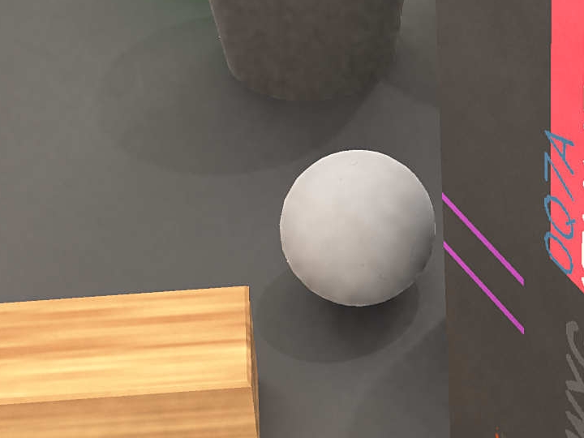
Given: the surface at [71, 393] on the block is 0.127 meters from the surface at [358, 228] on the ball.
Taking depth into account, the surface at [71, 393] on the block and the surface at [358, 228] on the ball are 0.127 meters apart.
